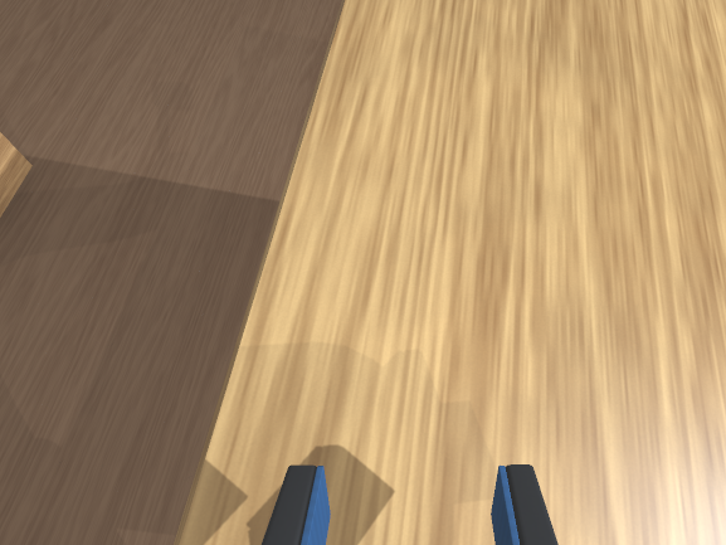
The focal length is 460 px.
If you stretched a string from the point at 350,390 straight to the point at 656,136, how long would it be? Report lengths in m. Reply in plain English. Measured point to point, the point at 350,390 and the point at 656,136 are 0.184 meters apart.
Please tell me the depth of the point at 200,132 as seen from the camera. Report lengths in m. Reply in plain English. In camera coordinates, the point at 200,132 has a depth of 1.271 meters.
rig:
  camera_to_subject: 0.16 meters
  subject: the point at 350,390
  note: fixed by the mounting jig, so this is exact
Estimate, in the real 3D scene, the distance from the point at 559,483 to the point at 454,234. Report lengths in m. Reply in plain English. Measured in 3D, the distance from the point at 559,483 to the point at 454,234 is 0.1 meters.
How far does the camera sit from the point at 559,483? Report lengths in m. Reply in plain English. The point at 559,483 is at a depth of 0.147 meters.
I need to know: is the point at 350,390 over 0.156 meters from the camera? Yes
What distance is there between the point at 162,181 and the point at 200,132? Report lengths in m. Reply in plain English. As the crow flies, the point at 162,181 to the point at 200,132 is 0.181 meters.
